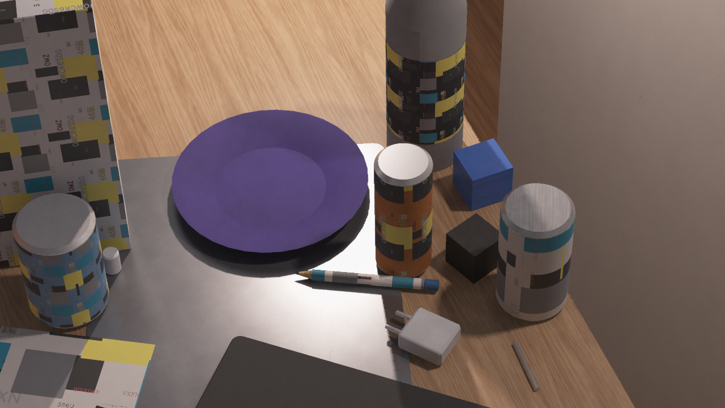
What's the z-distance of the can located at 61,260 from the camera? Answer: 164 cm
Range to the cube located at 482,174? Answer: 178 cm
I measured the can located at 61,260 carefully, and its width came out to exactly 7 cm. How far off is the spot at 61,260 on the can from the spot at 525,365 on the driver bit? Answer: 41 cm
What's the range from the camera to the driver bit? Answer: 162 cm
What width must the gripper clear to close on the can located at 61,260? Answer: 7 cm
